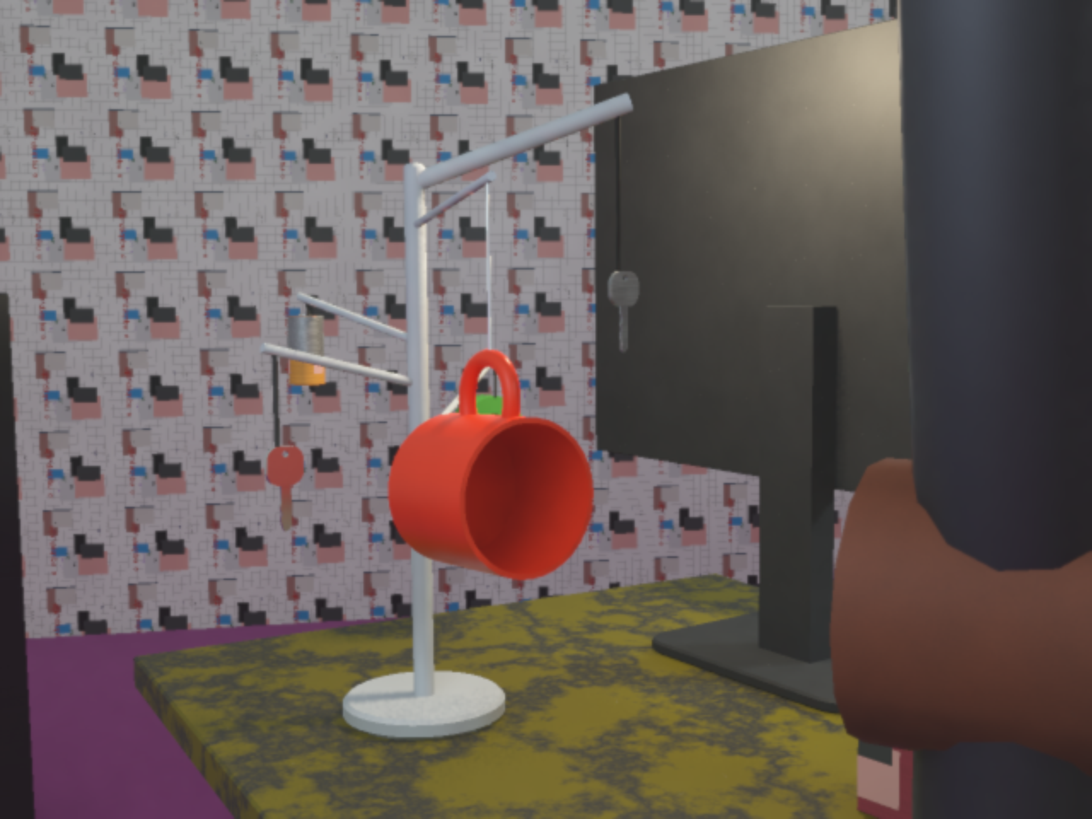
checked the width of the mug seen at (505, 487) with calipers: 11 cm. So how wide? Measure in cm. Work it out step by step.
Actual size = 11.0 cm (given)
So the width is 11.0 cm.
